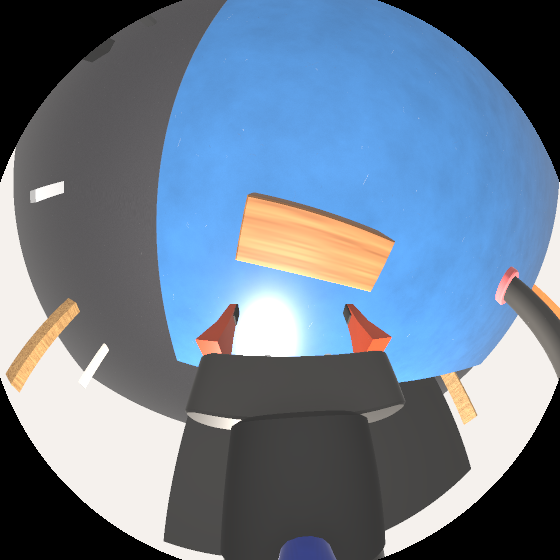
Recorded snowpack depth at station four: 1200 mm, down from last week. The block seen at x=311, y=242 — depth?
130 mm.
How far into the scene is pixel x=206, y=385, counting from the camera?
75 mm.
